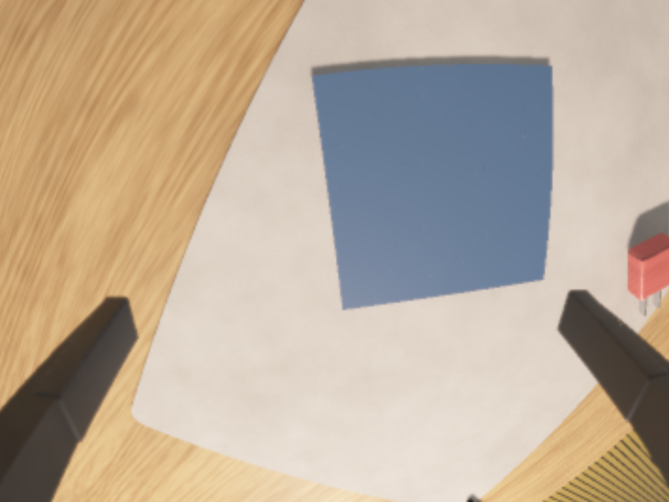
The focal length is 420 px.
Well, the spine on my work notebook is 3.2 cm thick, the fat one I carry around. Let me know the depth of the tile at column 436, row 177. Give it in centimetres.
17.2 cm
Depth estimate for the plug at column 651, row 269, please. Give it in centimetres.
18.5 cm
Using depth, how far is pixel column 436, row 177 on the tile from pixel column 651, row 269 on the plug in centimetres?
13.9 cm
